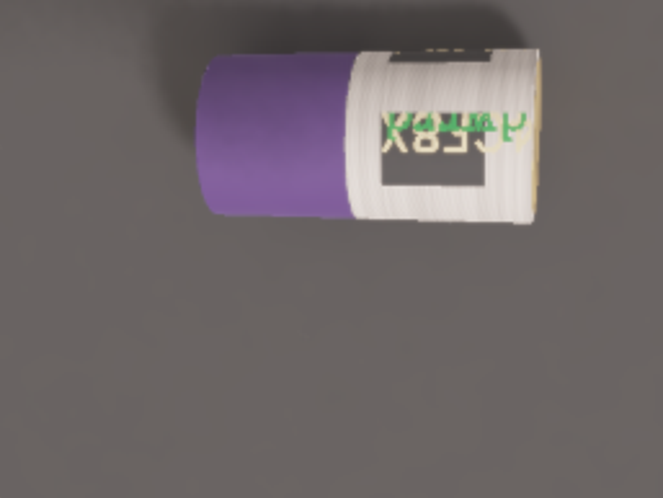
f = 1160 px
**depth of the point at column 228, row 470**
24.5 cm.

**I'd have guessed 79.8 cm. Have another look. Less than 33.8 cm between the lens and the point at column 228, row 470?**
Yes.

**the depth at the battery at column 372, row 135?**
17.3 cm.

